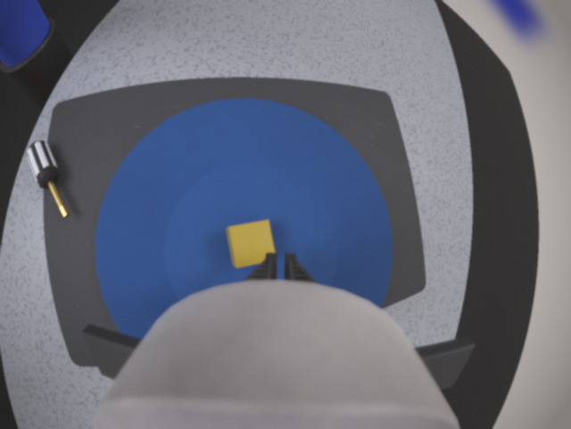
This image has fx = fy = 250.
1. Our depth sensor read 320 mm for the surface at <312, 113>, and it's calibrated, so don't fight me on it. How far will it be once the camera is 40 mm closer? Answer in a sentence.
Going by the figure you gave, it's 280 mm.
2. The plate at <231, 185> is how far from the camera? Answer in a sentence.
The depth is 271 mm.
